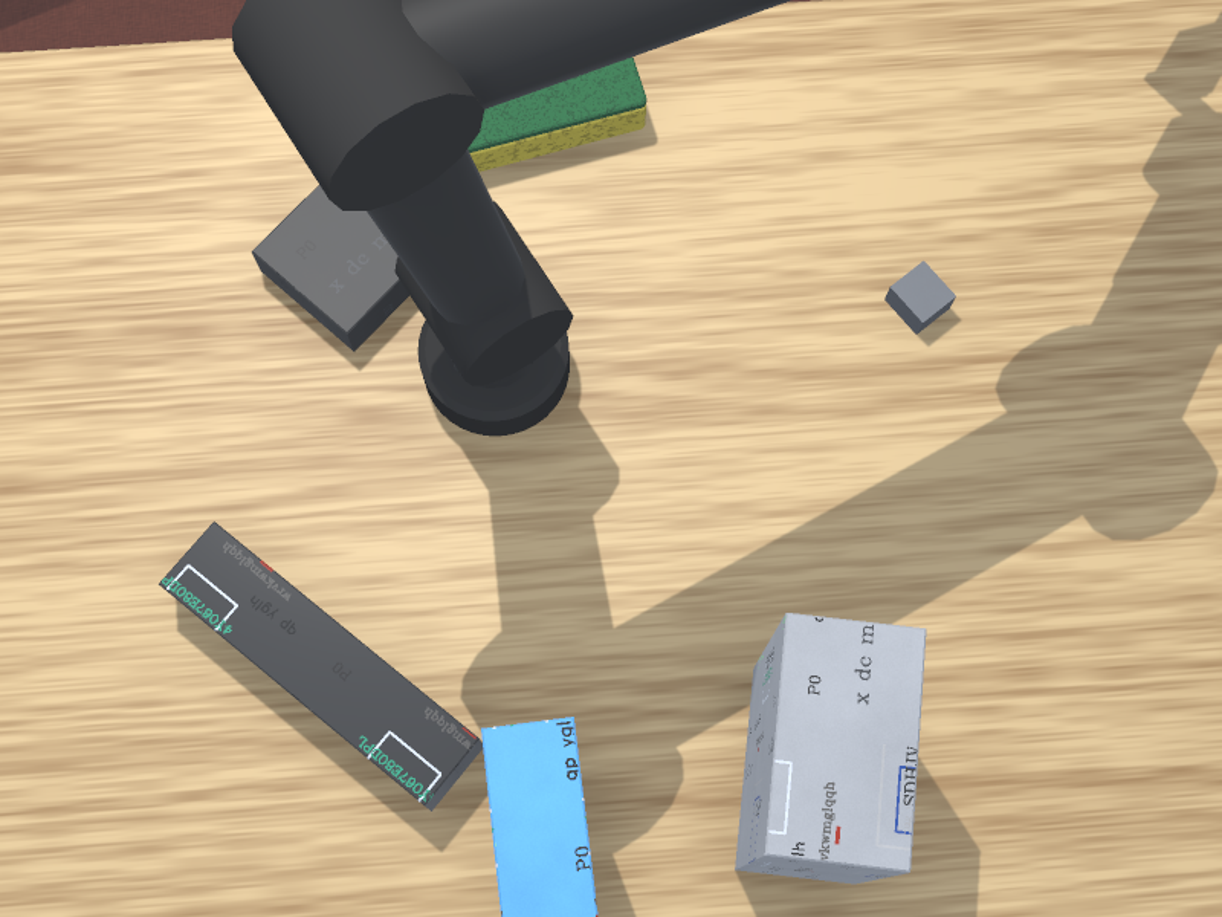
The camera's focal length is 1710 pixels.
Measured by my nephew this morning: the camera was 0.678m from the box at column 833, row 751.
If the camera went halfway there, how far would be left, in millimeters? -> 339mm
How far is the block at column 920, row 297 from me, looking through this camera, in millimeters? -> 871mm
